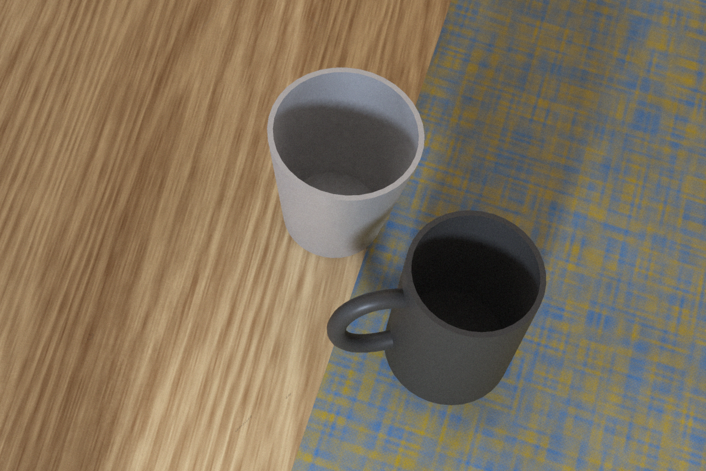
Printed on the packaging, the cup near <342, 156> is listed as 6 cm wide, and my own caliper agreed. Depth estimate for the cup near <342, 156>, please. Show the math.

True size ≈ 6.0 cm (from the question)
Opposite edges: (274, 175), (423, 145)
Size in the image = sqrt((423 - 274)^2 + (175 - 145)^2) = 152 px
Focal length ≈ 1280 px
Depth = focal length * true size / size in the image = 1280 * 6.0 / 152 = 50.5 cm
